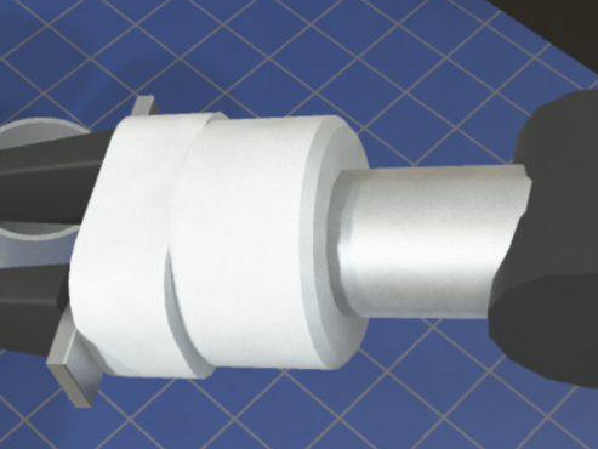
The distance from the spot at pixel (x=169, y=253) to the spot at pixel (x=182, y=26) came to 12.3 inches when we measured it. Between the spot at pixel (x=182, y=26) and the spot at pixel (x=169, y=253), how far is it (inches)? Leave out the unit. 12.3
